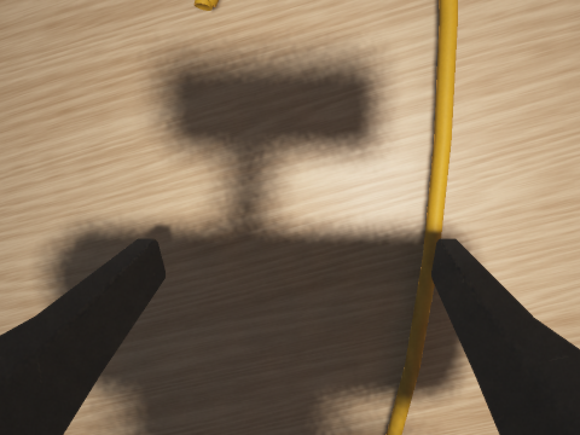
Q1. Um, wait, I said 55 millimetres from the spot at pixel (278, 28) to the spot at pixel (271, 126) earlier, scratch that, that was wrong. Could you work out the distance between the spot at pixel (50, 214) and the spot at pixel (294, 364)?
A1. 118 millimetres

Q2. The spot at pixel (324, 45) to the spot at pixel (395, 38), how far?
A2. 26 millimetres

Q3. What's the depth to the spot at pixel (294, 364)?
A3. 143 millimetres

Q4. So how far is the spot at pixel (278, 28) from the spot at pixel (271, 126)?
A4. 34 millimetres

